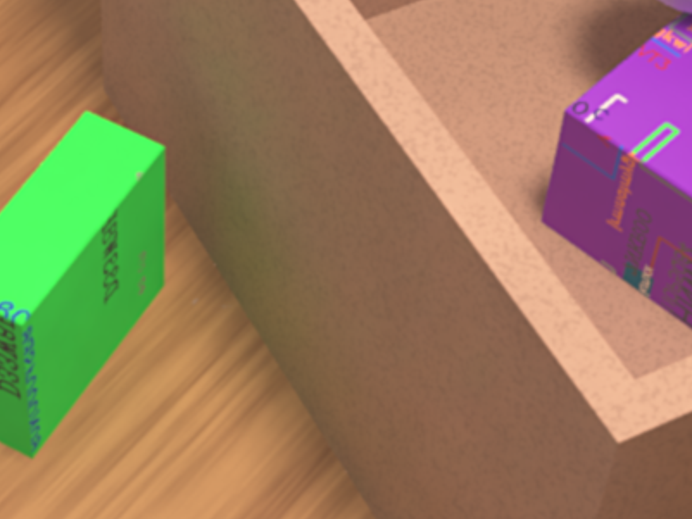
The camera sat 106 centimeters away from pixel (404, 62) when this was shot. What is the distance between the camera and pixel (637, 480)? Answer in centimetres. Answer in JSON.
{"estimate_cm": 70.6}
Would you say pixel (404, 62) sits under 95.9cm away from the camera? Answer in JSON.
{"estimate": false}
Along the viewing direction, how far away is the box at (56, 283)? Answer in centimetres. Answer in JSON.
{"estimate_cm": 85.3}
